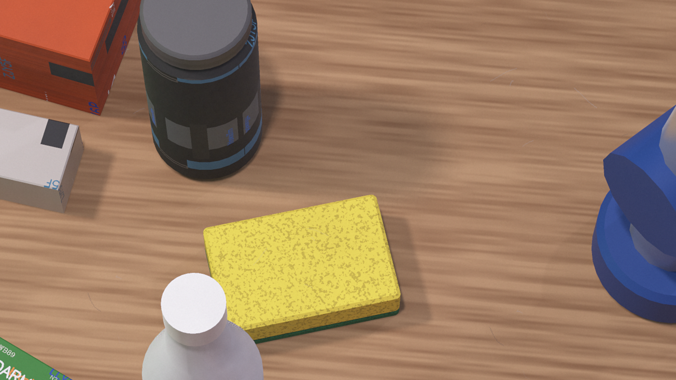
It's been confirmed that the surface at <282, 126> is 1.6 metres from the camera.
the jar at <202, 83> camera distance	1.45 metres
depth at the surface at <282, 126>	1.6 metres
